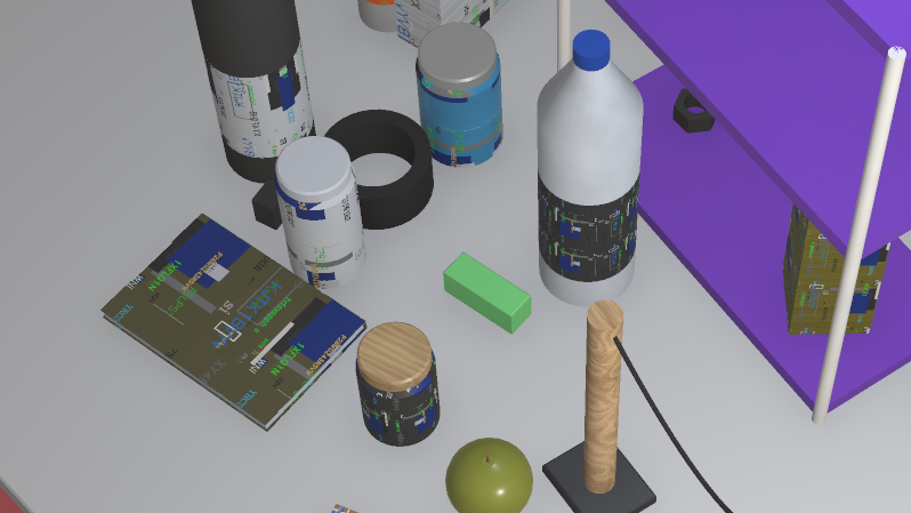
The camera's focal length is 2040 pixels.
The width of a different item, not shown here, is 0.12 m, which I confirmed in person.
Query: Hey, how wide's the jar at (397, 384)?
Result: approx. 0.07 m
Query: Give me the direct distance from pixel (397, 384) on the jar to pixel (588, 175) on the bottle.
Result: approx. 0.23 m
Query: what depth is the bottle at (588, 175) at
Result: approx. 1.69 m
